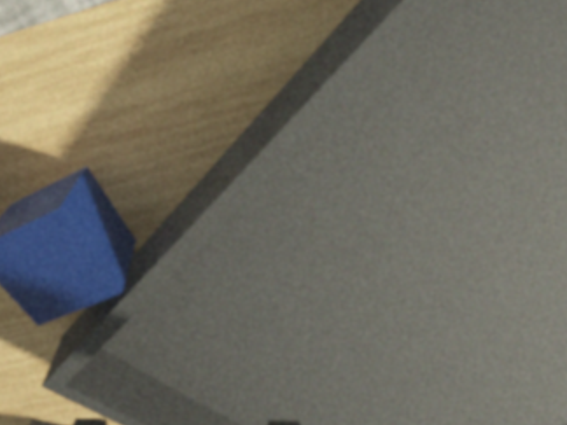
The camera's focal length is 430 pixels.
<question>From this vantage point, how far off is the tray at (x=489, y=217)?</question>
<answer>Somewhere near 16.9 centimetres.</answer>
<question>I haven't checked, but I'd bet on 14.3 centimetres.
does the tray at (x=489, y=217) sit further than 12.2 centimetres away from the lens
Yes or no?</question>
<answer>yes</answer>
